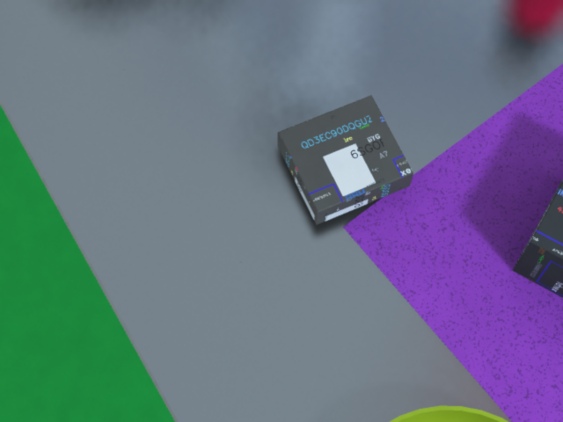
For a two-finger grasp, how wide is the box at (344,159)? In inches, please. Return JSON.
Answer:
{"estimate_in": 3.4}
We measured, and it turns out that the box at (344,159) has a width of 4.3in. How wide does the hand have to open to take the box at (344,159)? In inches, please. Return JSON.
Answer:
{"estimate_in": 4.3}
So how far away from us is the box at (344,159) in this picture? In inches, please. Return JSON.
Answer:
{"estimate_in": 42.1}
